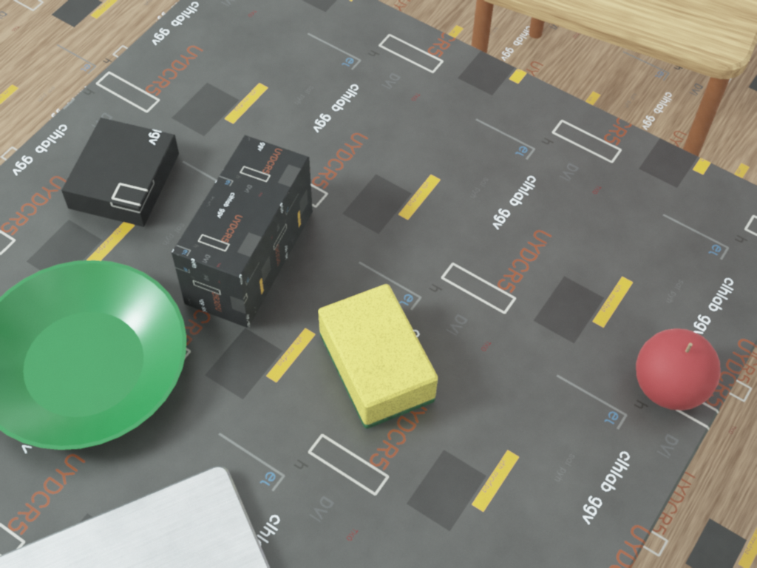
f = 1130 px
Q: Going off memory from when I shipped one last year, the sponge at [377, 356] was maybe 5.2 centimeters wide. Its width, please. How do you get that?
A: Distance from the camera ≈ 83.8 cm
Endpoints: (339, 373), (416, 336)
Apparent span = √((416 - 339)² + (373 - 336)²) = 85 px
Physical span = distance from the camera × apparent span / focal length = 83.8 × 85 / 1130 = 6.3 cm
